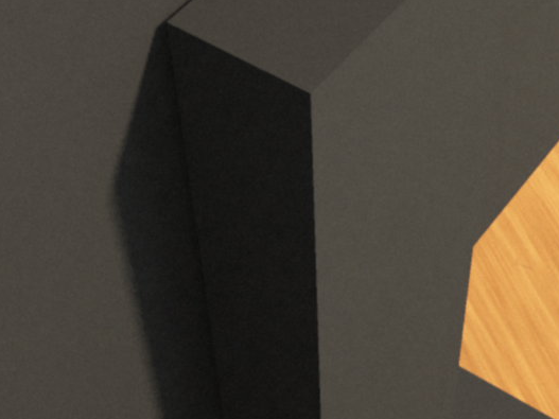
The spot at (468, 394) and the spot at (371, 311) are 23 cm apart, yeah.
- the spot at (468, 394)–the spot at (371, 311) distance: 23 cm
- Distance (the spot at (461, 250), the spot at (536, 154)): 11.9 cm
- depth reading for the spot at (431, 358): 27.6 cm
